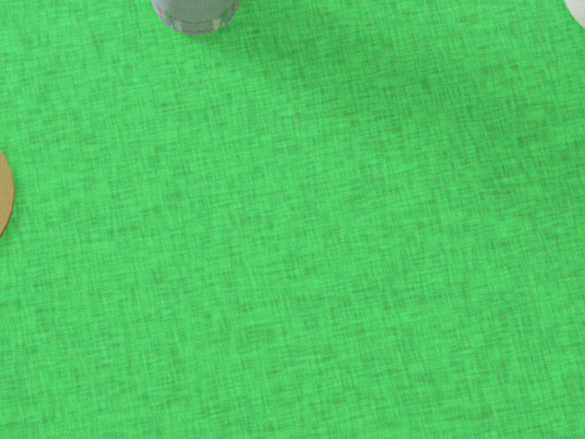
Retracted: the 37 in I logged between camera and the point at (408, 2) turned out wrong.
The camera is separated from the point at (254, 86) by 44.6 in.
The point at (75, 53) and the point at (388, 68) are 7.2 in apart.
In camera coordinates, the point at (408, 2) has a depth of 45.4 in.
